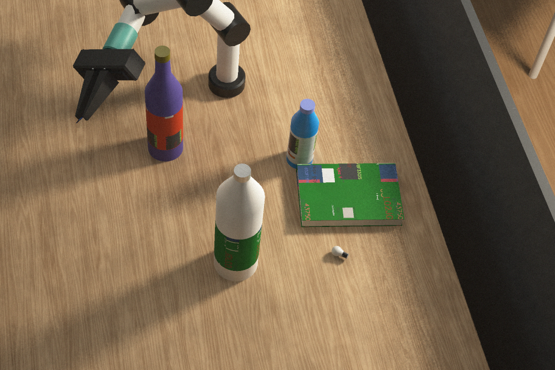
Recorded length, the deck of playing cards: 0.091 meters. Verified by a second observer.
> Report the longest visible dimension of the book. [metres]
0.21 metres
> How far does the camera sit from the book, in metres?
2.06 metres
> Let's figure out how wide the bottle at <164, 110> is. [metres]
0.07 metres
